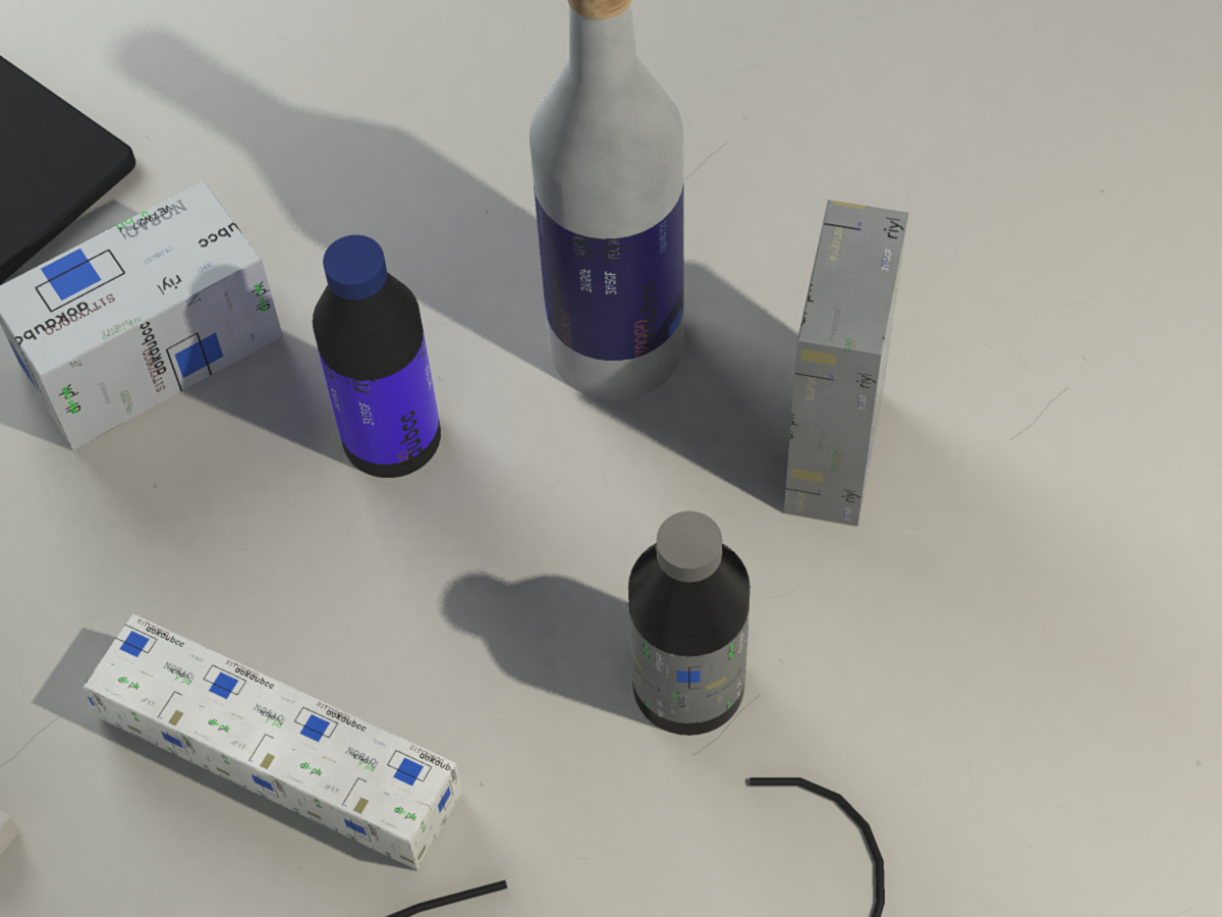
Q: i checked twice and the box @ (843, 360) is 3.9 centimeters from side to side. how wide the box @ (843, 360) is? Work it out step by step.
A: Physical span: about 3.9 cm (as stated)
No estimate is needed, so the answer is 3.9 cm.
